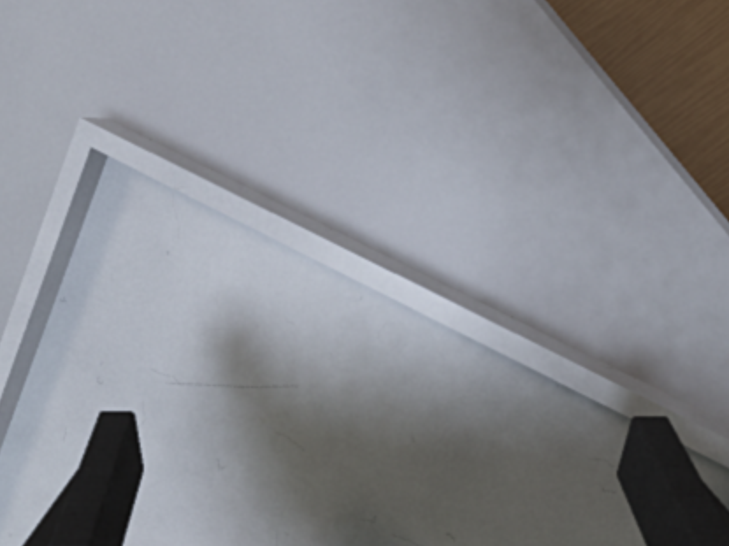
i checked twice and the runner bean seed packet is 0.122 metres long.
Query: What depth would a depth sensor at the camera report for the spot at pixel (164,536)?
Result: 0.206 metres
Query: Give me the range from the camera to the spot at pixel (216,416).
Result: 0.196 metres
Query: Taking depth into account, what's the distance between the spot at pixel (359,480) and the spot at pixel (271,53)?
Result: 0.108 metres
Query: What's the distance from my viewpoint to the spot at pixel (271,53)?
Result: 0.179 metres
